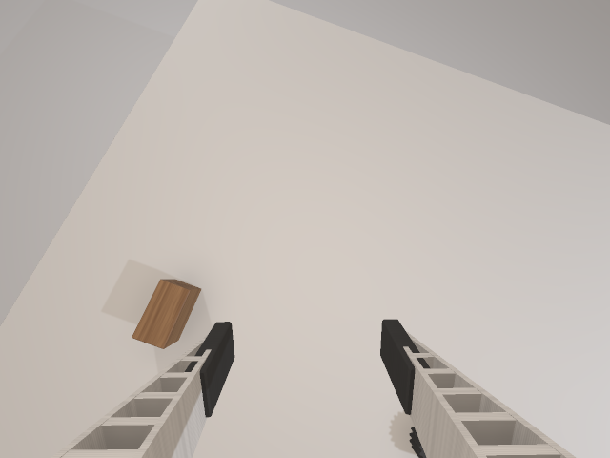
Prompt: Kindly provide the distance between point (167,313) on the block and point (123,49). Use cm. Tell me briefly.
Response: Approximately 137.9 cm.

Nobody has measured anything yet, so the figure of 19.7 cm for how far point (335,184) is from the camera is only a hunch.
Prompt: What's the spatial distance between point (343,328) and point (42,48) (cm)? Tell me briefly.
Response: 164.8 cm

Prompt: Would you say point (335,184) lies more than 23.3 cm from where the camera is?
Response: Yes

